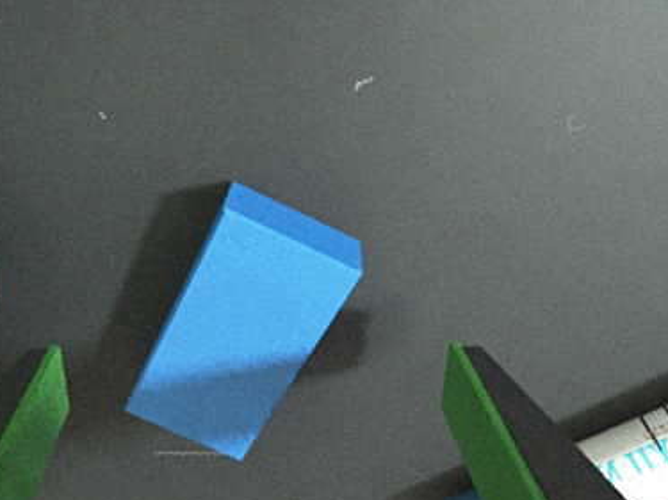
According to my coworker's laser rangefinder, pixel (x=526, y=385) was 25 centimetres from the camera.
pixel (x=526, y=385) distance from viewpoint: 25 centimetres
